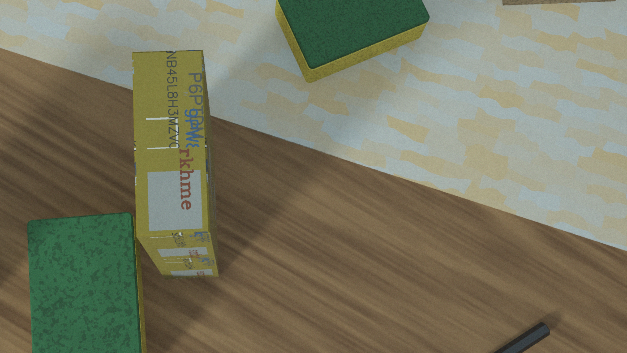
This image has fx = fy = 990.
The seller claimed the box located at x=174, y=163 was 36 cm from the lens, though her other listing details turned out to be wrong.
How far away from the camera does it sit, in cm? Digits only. 47.1
